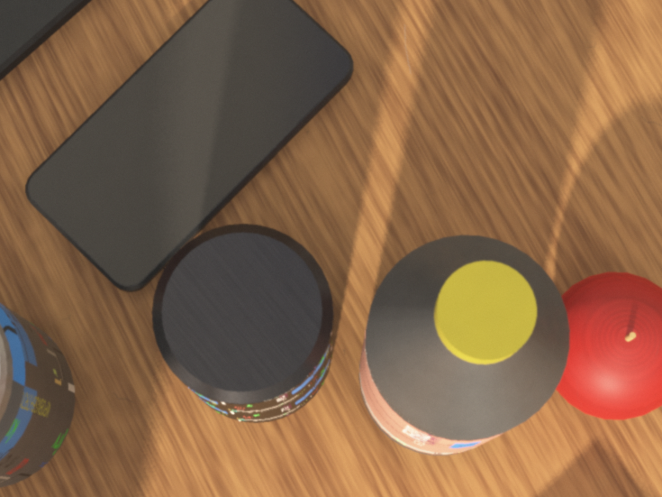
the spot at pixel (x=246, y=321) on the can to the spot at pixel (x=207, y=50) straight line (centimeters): 17.8
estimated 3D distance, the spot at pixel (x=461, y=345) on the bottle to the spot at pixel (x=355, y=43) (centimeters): 27.3
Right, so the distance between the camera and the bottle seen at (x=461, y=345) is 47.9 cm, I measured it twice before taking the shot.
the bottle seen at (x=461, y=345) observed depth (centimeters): 47.9
